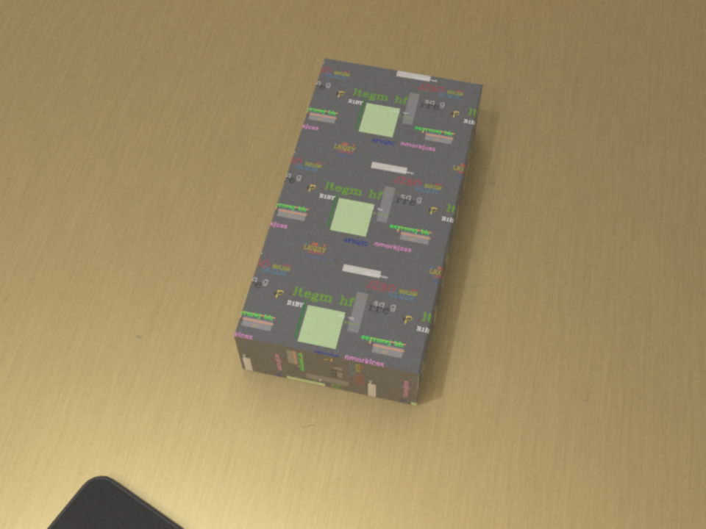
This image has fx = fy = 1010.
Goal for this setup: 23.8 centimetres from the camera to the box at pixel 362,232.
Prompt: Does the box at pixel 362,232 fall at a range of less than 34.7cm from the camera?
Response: No

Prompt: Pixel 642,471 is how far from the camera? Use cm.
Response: 47.5cm

